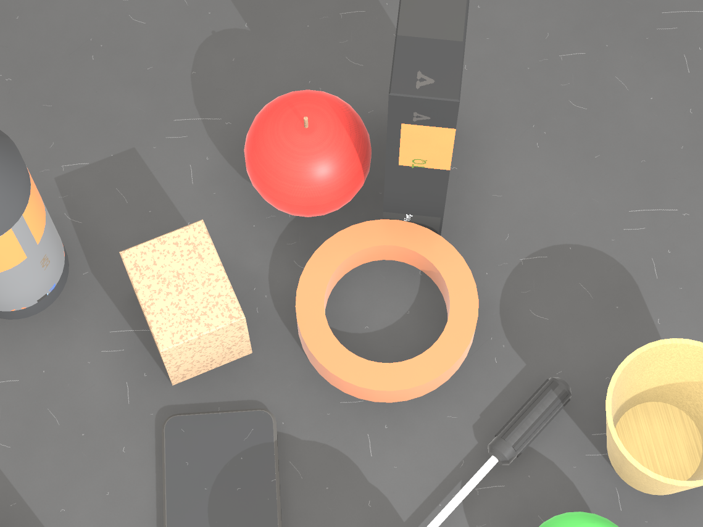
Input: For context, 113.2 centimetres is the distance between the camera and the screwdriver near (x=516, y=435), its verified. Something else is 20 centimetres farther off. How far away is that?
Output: 133.2 centimetres
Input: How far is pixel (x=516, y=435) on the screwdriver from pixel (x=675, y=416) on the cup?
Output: 13.1 centimetres
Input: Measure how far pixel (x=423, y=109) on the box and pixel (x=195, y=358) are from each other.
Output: 27.8 centimetres
